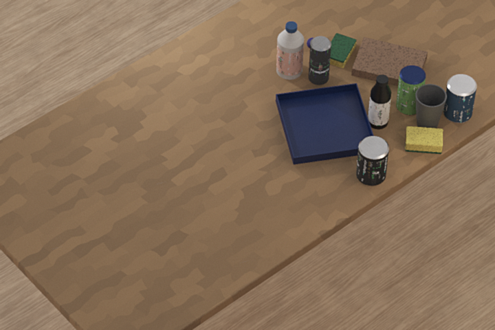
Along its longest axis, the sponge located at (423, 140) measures 0.09 m.
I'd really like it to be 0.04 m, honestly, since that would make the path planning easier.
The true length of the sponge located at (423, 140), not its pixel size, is 0.09 m.
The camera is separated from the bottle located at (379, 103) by 4.45 m.
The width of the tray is 0.22 m.
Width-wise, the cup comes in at 0.07 m.
